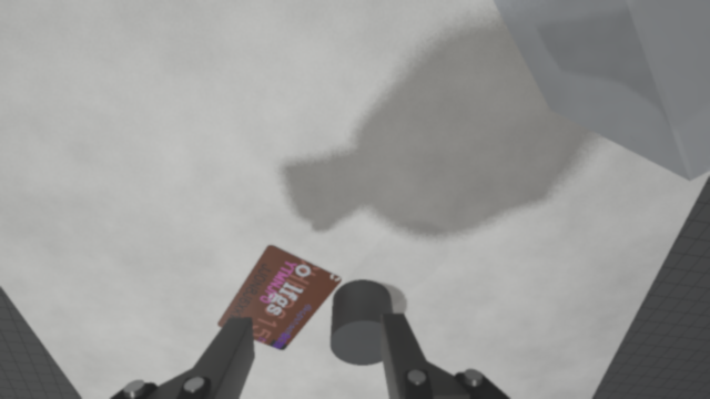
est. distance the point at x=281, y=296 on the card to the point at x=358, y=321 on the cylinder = 2.5 inches.
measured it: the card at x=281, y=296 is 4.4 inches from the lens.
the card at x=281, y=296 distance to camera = 4.4 inches.
